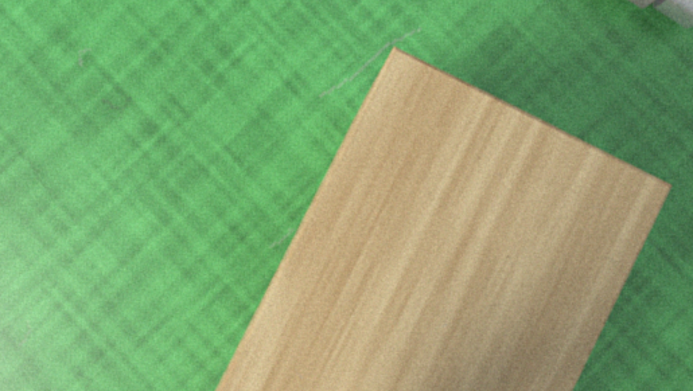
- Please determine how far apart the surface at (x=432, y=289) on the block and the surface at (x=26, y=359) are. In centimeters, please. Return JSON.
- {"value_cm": 11.9}
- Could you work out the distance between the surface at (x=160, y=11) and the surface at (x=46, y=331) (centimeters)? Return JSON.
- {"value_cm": 8.7}
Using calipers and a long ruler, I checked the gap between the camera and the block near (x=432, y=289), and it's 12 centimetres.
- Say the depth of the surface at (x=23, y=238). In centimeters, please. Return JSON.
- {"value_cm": 18.1}
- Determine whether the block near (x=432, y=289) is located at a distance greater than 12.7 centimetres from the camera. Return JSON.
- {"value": false}
